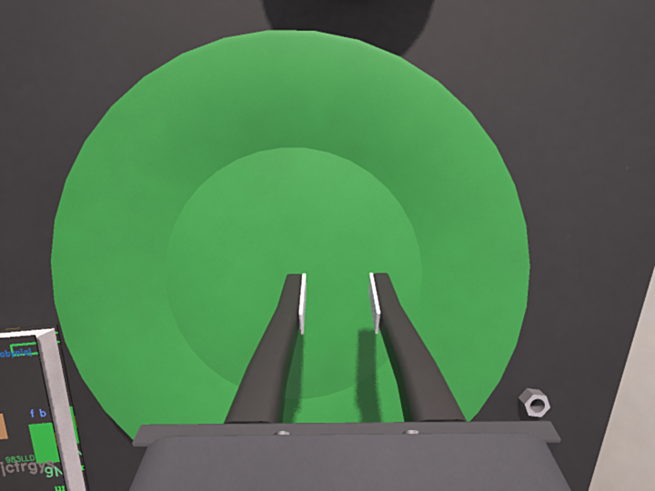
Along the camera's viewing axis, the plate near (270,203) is 18 centimetres out.
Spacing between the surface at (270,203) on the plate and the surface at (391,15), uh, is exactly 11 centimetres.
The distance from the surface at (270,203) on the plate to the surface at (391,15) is 11 centimetres.
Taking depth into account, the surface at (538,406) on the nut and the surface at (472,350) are 6 centimetres apart.
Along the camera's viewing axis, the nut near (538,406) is 19 centimetres out.
